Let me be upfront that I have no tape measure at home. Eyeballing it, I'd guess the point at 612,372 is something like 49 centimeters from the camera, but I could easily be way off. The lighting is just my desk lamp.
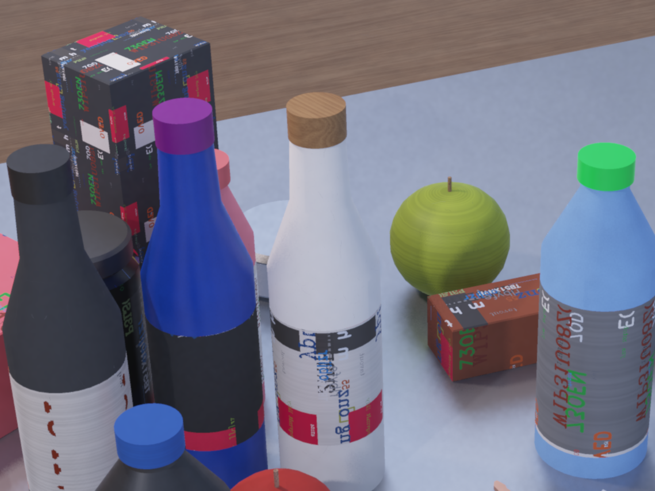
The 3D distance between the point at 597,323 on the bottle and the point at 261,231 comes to 30.6 centimeters.
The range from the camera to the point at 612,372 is 86.8 centimeters.
